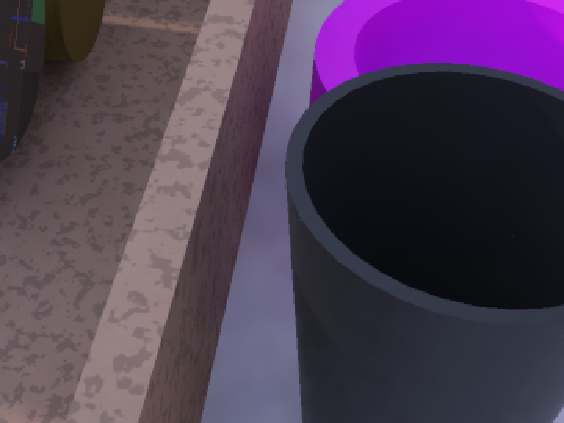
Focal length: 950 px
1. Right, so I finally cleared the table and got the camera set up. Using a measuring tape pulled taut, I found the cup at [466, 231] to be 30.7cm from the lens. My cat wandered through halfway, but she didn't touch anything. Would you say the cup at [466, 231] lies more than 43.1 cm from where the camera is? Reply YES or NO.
NO.
